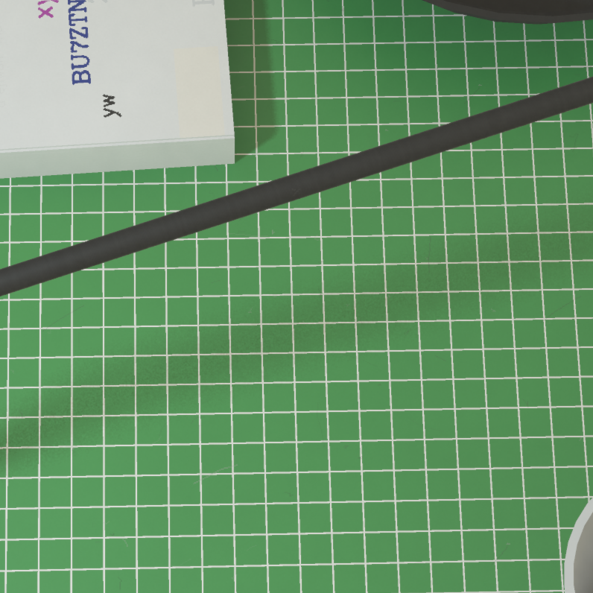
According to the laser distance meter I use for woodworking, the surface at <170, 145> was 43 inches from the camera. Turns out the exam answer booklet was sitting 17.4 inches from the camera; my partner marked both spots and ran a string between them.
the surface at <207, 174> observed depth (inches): 43.7
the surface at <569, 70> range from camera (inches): 44.5
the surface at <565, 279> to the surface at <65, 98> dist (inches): 8
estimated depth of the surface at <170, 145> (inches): 43
